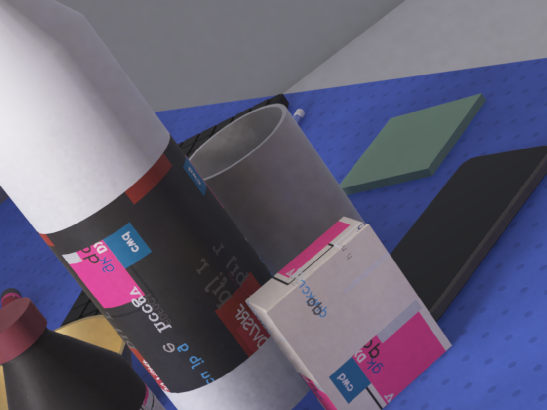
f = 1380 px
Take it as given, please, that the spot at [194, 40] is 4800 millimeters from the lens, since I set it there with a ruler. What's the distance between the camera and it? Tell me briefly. According to the information above, 4800 millimeters.
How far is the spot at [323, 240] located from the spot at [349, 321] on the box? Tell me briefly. Straight line: 59 millimeters.
